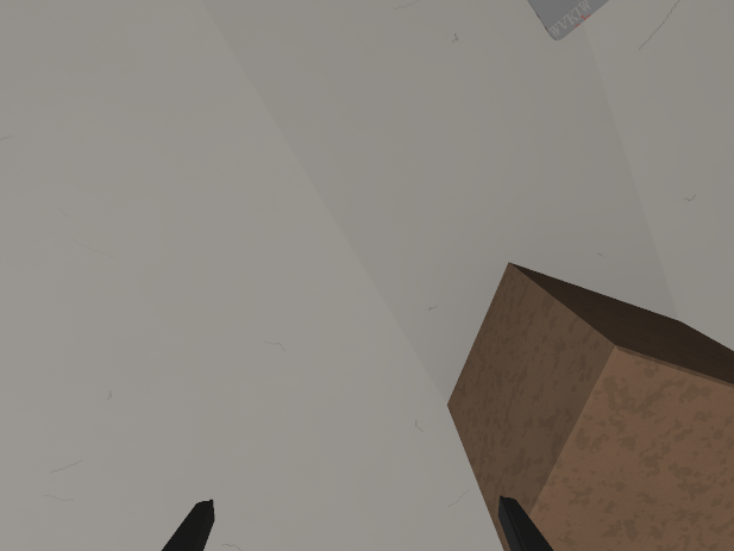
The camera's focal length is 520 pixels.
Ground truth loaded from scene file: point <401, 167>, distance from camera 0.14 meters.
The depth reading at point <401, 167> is 0.14 meters.
